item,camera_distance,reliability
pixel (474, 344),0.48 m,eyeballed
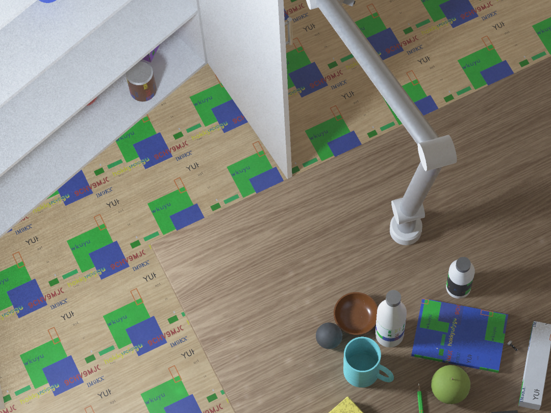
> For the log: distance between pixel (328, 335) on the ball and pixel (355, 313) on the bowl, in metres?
0.1 m
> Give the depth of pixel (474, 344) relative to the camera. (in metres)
3.51 m
